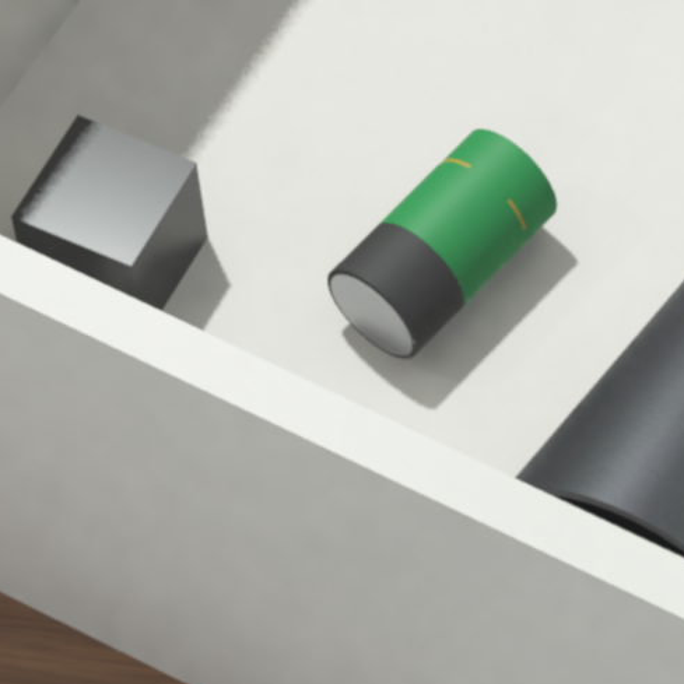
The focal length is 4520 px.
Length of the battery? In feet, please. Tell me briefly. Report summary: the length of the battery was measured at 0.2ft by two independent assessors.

0.2ft end to end.

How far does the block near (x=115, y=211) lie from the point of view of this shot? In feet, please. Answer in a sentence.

The camera is 3.7ft from the block near (x=115, y=211).

